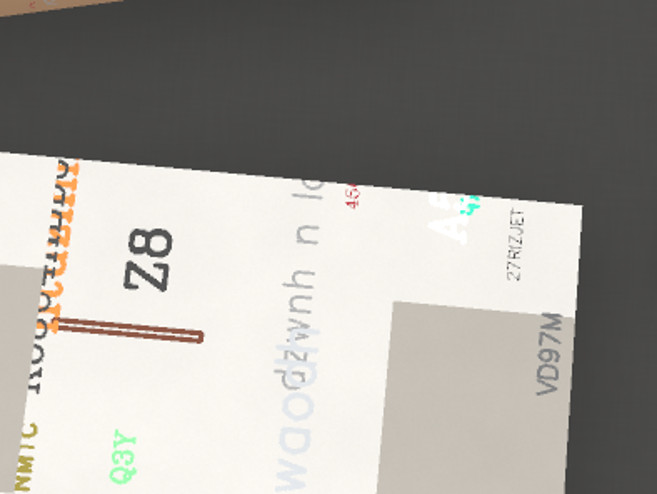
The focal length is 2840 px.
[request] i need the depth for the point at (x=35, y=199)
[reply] 78.3 cm
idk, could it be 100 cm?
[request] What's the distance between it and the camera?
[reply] 78.3 cm
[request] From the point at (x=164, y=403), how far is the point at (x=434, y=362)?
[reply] 7.4 cm
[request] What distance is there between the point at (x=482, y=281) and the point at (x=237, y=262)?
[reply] 6.7 cm
